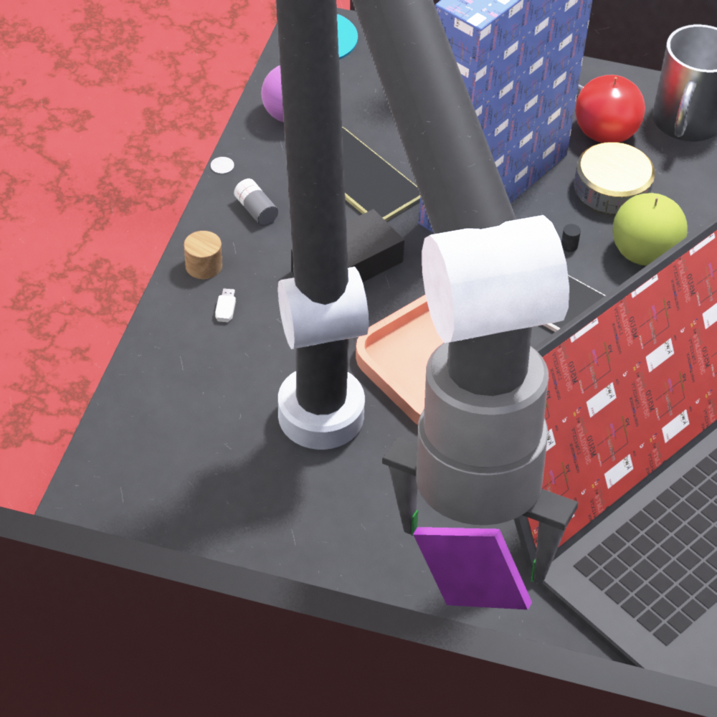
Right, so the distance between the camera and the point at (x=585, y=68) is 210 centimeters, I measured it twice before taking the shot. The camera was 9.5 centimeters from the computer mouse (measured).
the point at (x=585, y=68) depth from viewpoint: 210 centimeters
